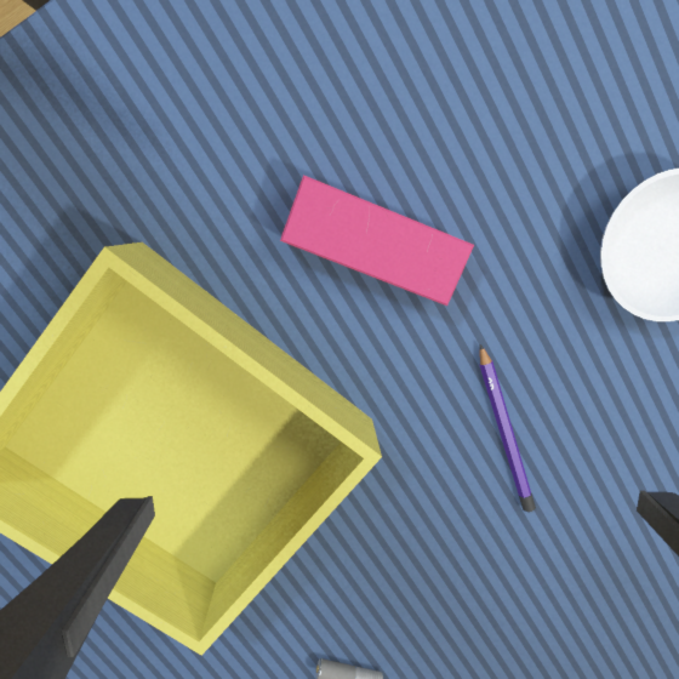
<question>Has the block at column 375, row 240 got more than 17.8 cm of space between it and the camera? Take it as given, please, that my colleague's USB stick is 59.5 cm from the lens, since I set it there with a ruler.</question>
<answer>Yes</answer>
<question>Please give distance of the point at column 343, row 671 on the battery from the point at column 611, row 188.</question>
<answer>It's about 38.7 cm.</answer>
